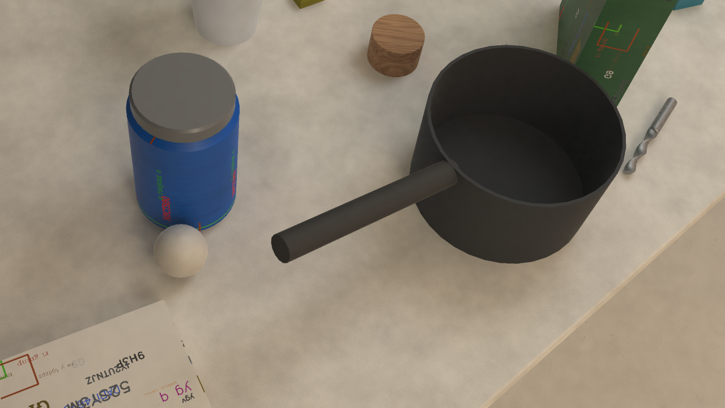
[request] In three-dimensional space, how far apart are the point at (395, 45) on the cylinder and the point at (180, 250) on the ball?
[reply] Somewhere around 300 mm.
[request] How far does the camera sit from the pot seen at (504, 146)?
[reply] I'd say 877 mm.
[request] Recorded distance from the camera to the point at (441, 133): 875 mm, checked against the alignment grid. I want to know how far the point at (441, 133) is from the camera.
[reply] 875 mm, going by the figure you gave.
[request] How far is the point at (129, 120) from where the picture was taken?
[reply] 691 mm.
